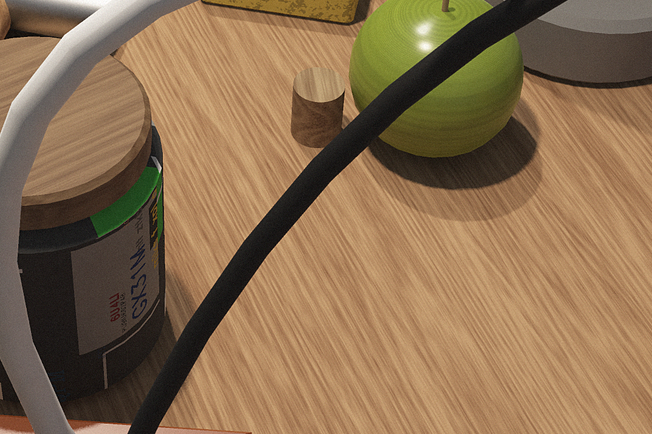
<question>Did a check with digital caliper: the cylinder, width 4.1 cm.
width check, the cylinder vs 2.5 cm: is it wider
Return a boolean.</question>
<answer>true</answer>
